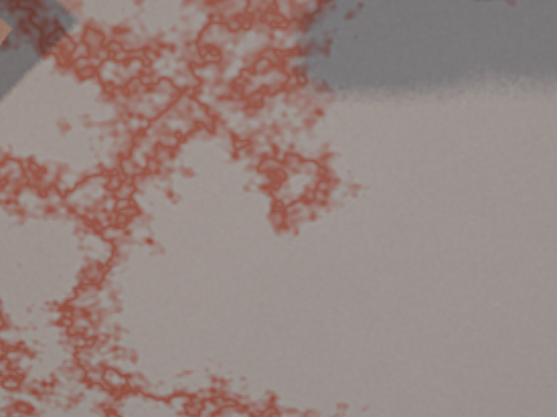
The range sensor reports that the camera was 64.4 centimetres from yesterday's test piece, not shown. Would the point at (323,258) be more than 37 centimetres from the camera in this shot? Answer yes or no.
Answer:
No
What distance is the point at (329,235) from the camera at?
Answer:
The camera is 23.6 centimetres from the point at (329,235).
